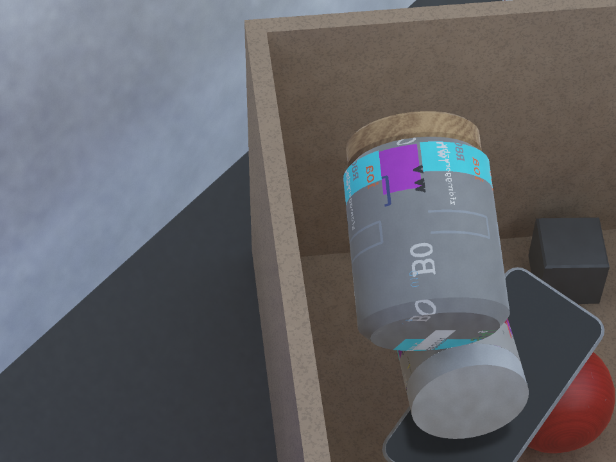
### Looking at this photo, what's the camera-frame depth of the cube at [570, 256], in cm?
96.4

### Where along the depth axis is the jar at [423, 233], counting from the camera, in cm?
72.8

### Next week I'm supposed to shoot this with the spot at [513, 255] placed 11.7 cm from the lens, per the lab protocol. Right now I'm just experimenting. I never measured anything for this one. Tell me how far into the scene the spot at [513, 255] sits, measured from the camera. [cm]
102

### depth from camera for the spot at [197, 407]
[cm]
94

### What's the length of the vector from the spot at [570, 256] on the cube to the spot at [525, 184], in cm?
6.1

